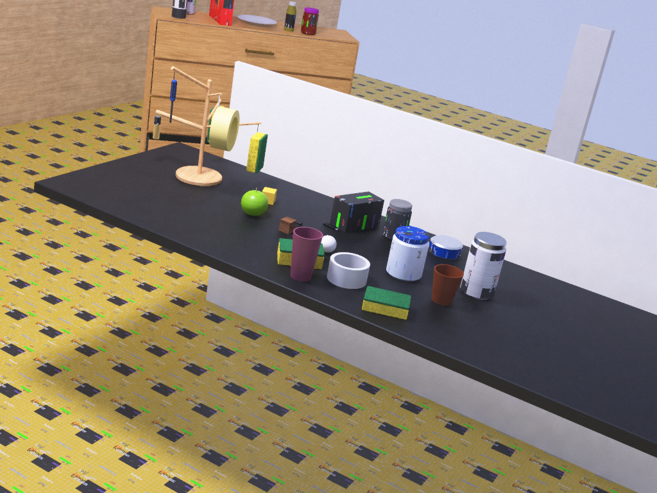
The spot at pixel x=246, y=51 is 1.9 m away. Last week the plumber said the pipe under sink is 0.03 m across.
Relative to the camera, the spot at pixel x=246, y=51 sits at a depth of 1.9 m.
